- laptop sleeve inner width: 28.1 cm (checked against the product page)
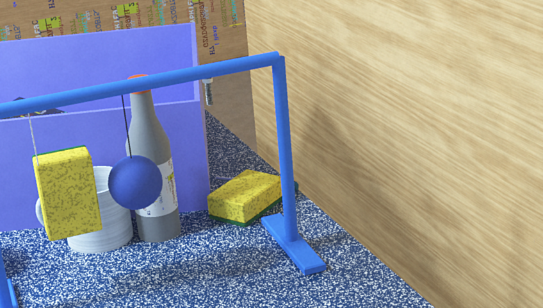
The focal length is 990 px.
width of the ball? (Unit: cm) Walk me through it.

Depth ≈ 119.9 cm
Edge pixels: (107, 182), (162, 182)
Apparent size = 162 - 107 = 55 px
Actual size = depth * apparent size / focal length = 119.9 * 55 / 990 = 6.7 cm
